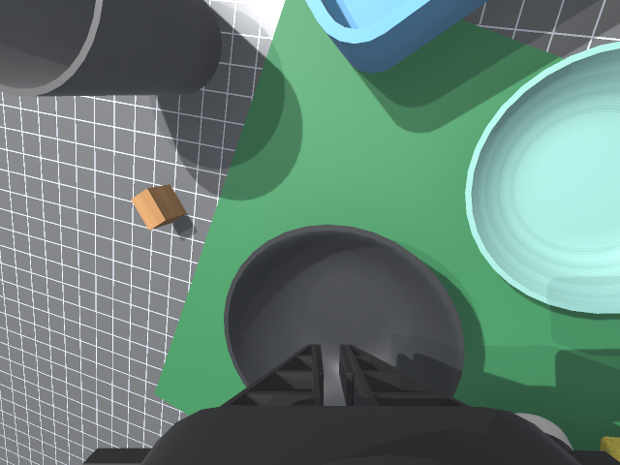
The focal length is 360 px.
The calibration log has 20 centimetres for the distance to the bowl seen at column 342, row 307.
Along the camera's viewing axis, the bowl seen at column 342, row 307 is 20 centimetres out.
